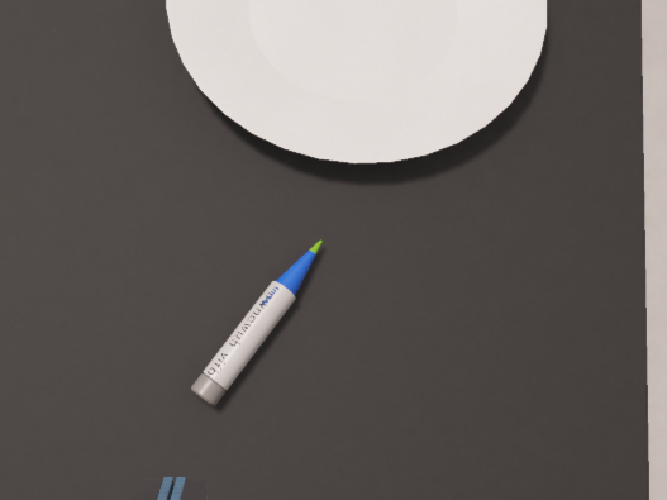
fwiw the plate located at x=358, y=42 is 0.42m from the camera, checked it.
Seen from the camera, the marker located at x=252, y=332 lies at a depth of 0.348m.
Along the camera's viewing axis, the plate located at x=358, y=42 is 0.42m out.
